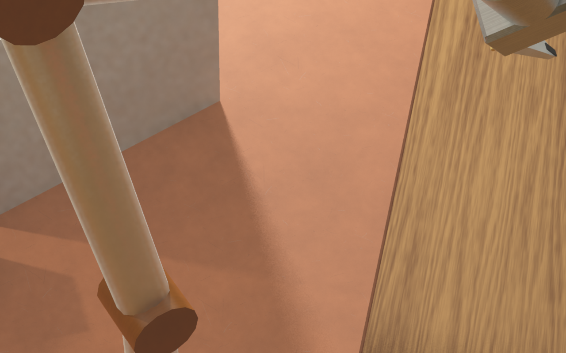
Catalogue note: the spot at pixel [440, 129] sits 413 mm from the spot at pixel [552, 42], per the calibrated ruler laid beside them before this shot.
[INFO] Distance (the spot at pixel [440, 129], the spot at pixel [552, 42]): 413 mm
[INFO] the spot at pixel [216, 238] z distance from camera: 1451 mm
